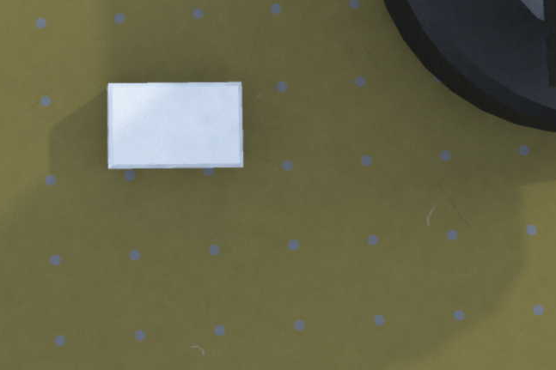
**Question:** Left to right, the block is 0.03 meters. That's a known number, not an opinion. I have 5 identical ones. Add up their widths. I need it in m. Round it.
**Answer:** 0.15 meters

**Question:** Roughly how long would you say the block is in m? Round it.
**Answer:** About 0.05 meters

